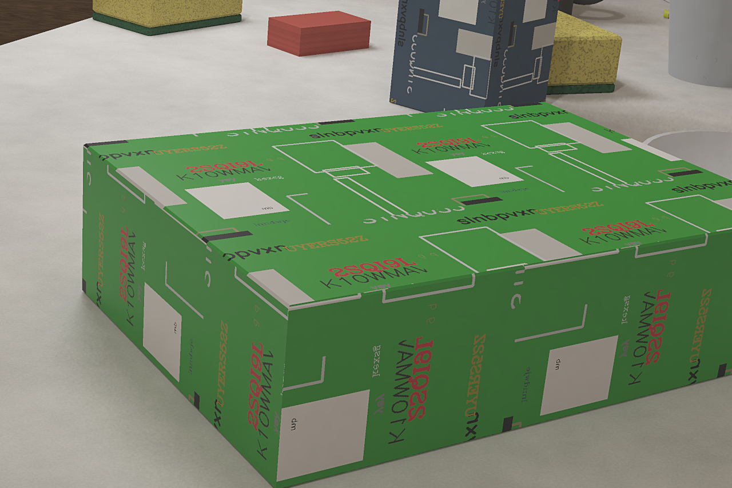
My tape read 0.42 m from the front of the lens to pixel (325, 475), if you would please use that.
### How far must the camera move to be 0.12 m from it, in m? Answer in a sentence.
Going by the figure you gave, it's 0.3 m.

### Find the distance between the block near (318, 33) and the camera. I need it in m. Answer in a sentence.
The depth is 0.951 m.

